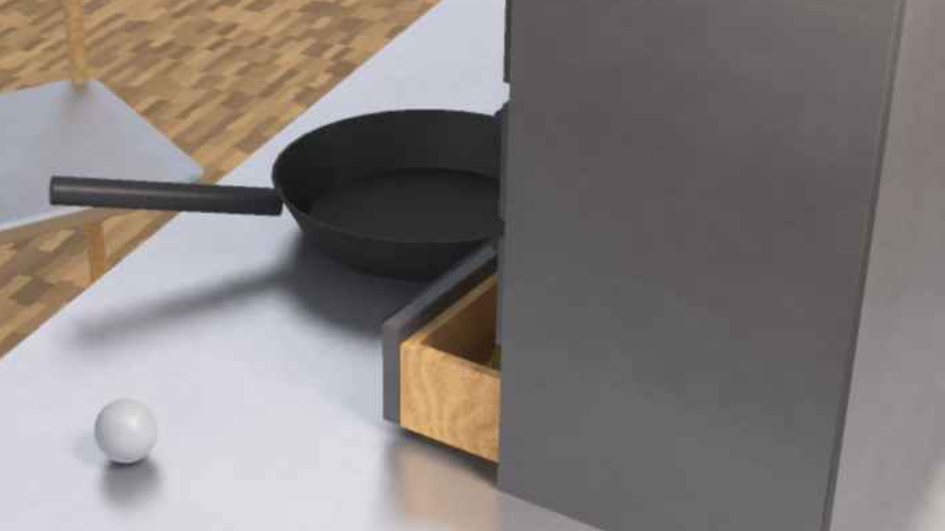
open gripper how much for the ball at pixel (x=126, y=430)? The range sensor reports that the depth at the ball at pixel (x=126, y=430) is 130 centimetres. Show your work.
Depth ≈ 130.0 cm (as stated)
Opposite edges: (93, 430), (158, 430)
Apparent size = 158 − 93 = 65 px
Focal length ≈ 1760 px
Real size = depth × apparent size / focal length = 130.0 × 65 / 1760 = 4.8 cm
